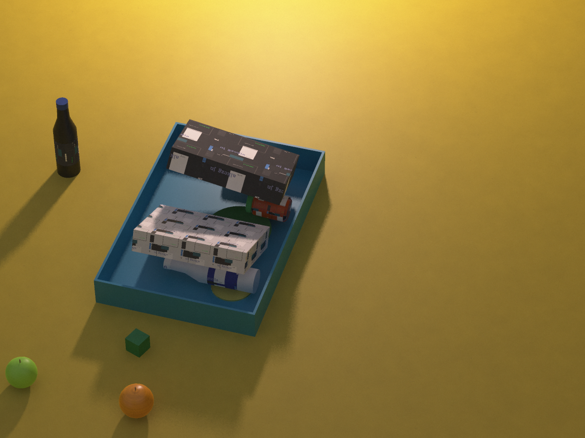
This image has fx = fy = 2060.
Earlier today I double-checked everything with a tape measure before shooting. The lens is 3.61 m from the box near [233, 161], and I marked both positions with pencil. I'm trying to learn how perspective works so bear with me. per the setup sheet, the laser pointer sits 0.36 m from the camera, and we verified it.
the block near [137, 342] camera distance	3.44 m
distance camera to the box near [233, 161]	3.61 m
